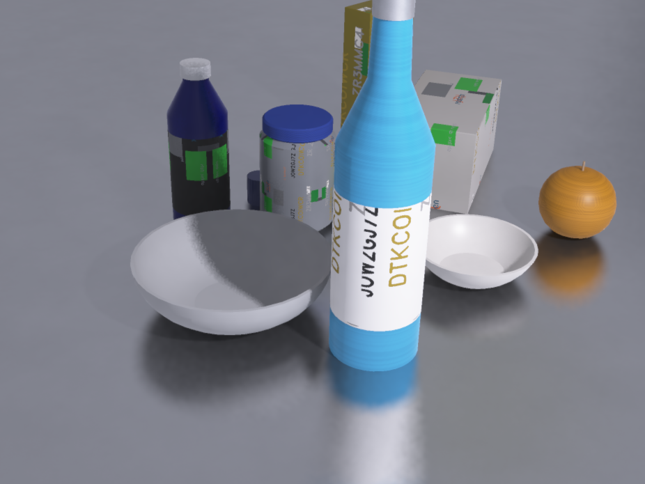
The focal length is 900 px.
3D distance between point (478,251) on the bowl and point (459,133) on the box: 0.13 m
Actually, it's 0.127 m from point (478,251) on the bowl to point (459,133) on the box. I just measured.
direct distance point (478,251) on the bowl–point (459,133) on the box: 0.127 m
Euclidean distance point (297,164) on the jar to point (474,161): 0.198 m
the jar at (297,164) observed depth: 0.866 m
